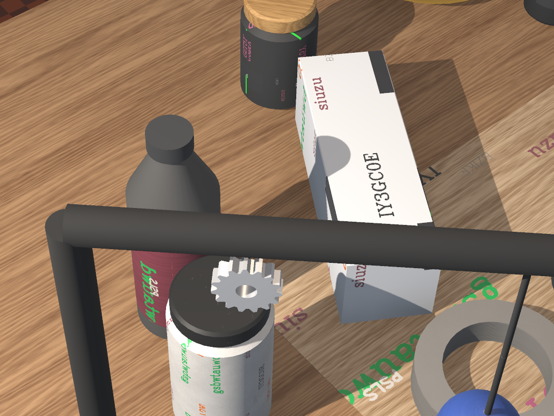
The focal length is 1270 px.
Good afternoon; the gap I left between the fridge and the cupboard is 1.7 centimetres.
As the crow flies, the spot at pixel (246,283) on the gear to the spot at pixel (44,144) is 55.9 centimetres.
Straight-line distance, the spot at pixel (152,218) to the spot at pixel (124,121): 57.1 centimetres.
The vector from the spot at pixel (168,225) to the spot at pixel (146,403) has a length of 41.5 centimetres.
